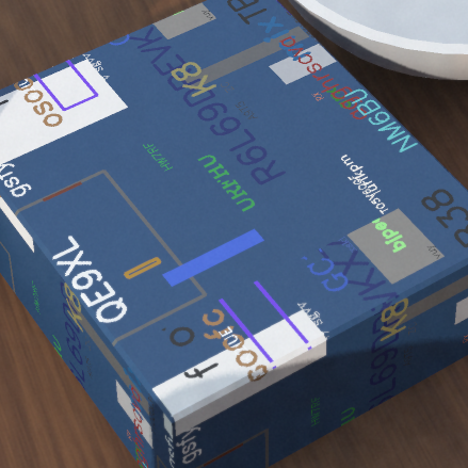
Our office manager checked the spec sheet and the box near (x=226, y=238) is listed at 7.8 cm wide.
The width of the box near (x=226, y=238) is 7.8 cm.
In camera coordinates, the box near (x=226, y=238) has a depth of 33.9 cm.
